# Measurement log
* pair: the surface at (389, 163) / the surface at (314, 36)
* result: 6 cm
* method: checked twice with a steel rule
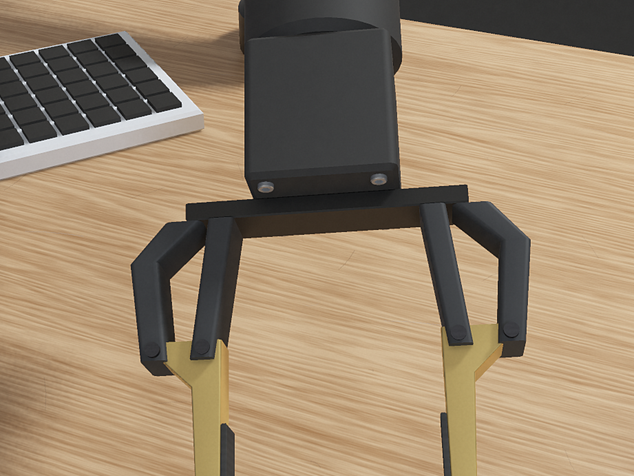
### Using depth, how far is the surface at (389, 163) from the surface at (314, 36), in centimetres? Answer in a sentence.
From the surface at (389, 163) to the surface at (314, 36) it is 6 cm.

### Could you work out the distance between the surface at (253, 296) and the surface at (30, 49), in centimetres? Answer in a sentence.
In the real scene, the surface at (253, 296) and the surface at (30, 49) are separated by 38.3 cm, point to point.

